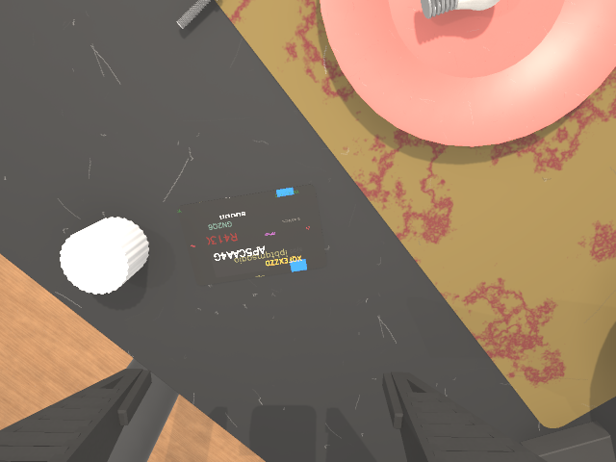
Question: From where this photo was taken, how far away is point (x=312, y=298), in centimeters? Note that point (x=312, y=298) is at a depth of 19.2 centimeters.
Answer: 19.2 centimeters.

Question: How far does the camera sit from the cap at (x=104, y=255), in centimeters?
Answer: 16.3 centimeters.

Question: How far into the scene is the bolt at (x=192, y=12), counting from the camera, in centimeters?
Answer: 15.4 centimeters.

